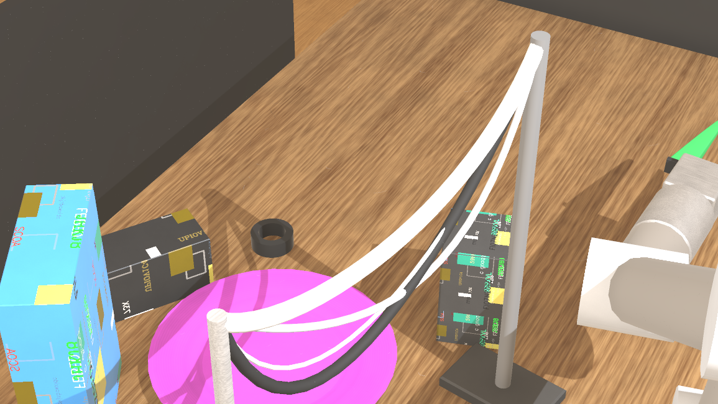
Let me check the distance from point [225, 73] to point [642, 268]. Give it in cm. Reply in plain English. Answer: Around 111 centimeters.
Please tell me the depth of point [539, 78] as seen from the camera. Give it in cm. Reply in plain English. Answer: Roughly 101 centimeters.
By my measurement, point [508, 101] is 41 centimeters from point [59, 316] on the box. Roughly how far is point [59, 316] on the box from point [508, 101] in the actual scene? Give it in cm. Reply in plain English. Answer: From what you told me, 41 centimeters.
